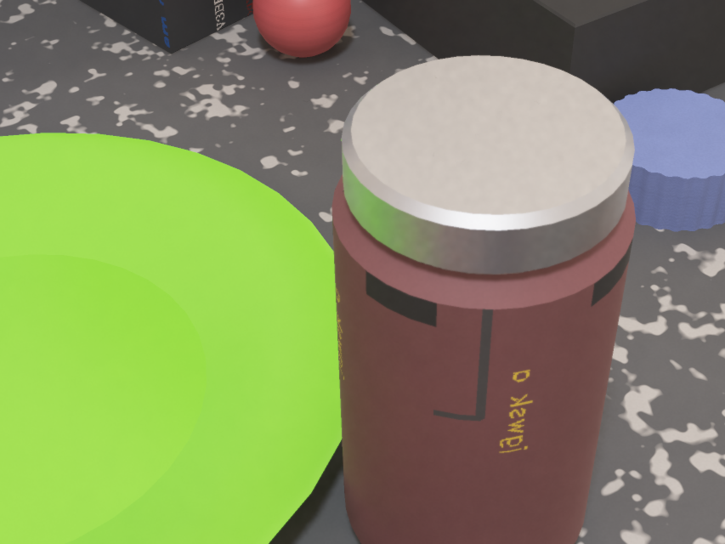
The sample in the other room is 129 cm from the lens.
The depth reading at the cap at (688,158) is 40.6 cm.
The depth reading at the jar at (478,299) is 23.6 cm.
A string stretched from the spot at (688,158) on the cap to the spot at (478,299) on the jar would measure 19.7 cm.
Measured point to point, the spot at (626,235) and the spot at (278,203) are 16.8 cm apart.
